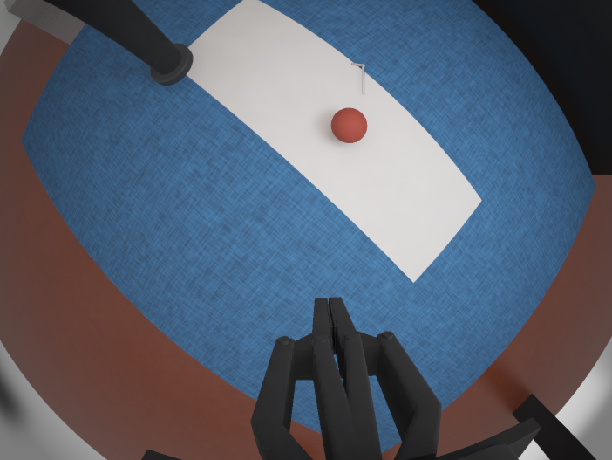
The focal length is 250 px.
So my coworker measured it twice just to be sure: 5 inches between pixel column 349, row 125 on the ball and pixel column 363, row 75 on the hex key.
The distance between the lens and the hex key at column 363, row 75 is 14.6 inches.
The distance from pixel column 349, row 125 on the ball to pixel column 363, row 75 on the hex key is 5 inches.
